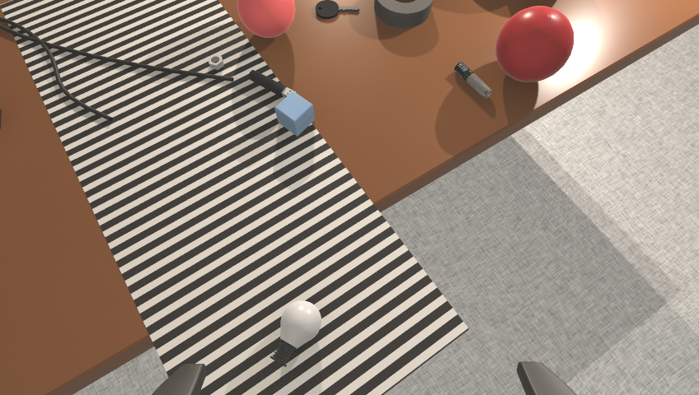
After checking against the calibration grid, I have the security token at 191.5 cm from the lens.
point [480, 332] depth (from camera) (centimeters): 95.3
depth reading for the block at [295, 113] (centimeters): 36.4
